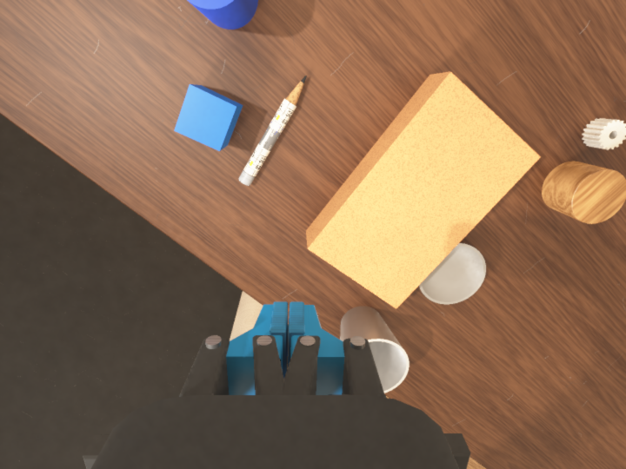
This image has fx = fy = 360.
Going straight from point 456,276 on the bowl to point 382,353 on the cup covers 13 cm.
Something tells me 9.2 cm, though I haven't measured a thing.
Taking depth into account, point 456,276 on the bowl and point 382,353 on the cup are 13 cm apart.
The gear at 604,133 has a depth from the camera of 37.2 cm.
